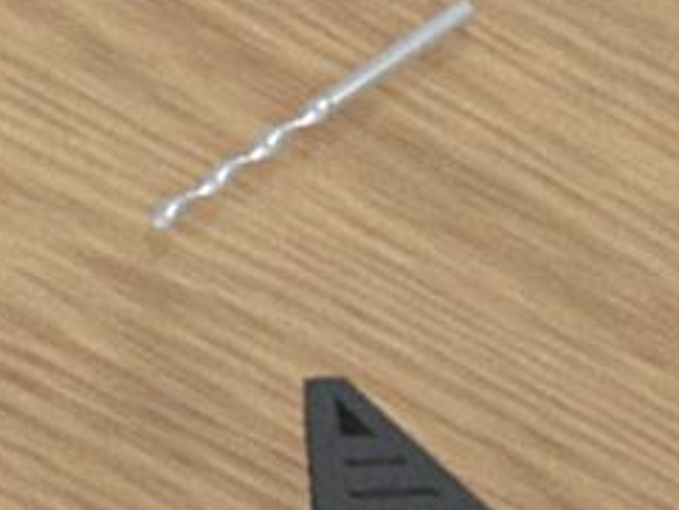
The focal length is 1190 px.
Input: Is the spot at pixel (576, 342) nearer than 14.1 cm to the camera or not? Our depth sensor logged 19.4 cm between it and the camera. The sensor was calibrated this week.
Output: No.
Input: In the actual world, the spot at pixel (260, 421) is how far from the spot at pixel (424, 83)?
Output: I get 5.9 cm.
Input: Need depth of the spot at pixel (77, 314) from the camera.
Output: The camera is 18.3 cm from the spot at pixel (77, 314).
